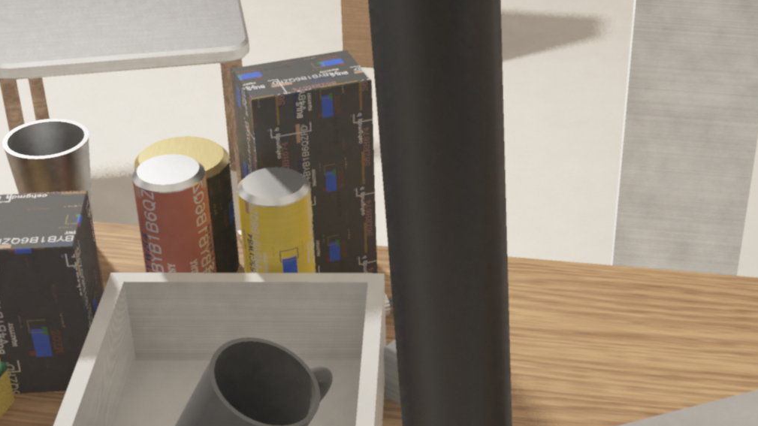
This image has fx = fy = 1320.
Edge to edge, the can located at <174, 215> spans 5.2 cm.
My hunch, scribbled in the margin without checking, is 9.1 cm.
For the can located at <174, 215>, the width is 5.2 cm.
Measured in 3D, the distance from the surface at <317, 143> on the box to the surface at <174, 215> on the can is 12.1 cm.
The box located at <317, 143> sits 100.6 cm from the camera.
